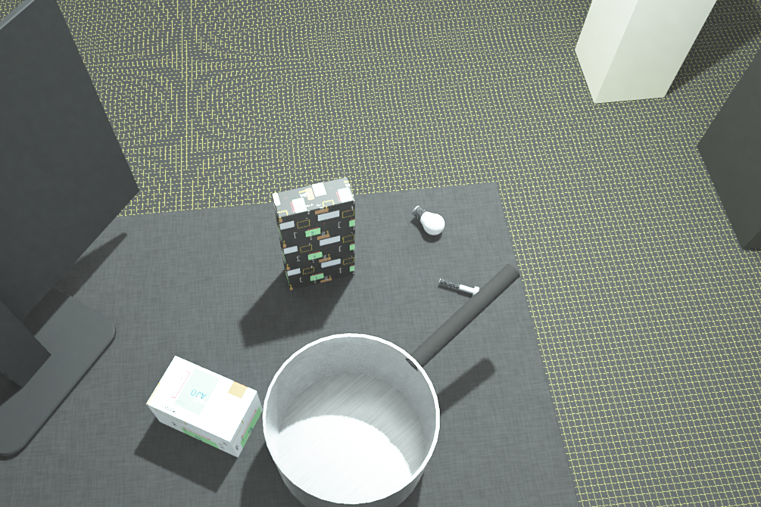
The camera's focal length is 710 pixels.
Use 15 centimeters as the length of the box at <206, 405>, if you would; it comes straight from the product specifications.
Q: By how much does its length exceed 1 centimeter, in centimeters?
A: 14 centimeters.
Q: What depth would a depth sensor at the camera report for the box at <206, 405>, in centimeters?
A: 100.8 centimeters.
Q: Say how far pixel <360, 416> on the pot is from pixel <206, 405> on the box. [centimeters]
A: 23.4 centimeters.
